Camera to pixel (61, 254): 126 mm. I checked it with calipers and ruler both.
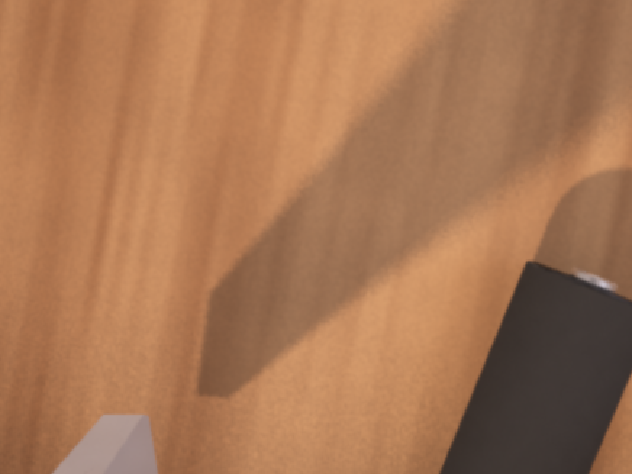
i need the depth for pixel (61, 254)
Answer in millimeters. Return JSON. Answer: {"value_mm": 126}
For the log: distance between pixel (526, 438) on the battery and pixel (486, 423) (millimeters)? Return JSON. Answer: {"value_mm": 6}
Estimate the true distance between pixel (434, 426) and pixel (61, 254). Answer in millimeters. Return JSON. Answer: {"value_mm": 63}
